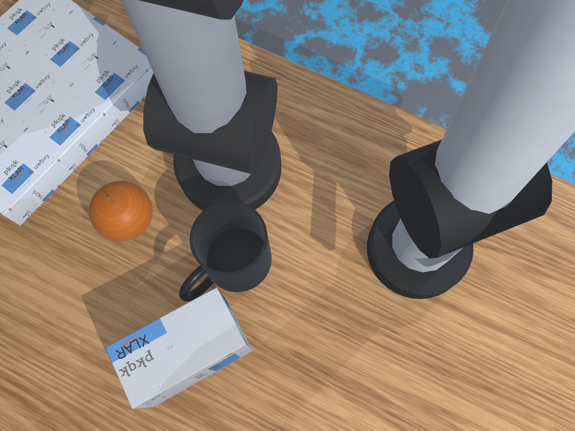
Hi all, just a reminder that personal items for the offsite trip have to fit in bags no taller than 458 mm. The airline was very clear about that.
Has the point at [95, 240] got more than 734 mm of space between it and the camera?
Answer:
no
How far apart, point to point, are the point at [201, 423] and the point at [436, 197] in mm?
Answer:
roughly 352 mm
